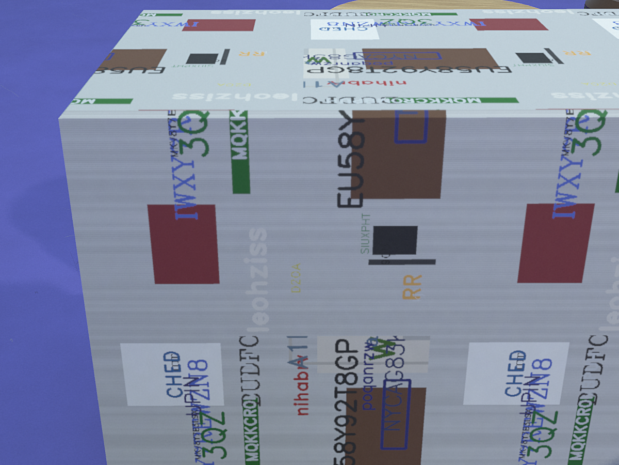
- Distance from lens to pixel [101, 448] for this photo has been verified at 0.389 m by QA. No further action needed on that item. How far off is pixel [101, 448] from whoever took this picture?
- 0.389 m
